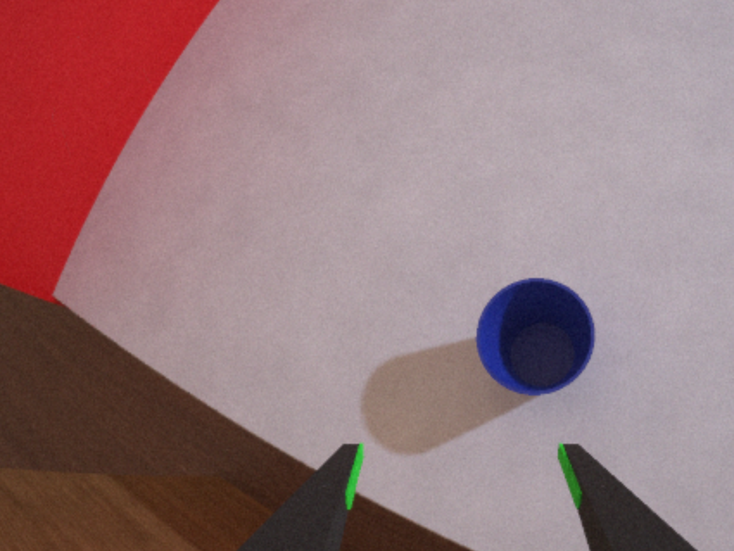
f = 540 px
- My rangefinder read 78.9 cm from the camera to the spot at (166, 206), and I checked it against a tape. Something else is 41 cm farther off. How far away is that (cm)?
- 119.9 cm
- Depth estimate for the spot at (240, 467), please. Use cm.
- 145 cm
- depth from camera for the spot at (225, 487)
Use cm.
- 139.1 cm
